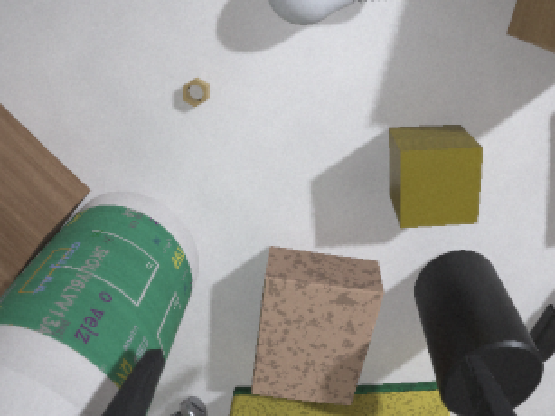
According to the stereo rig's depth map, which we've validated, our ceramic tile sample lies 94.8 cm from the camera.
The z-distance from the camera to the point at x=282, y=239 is 21.2 cm.
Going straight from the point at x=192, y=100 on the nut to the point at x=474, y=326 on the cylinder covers 13.5 cm.
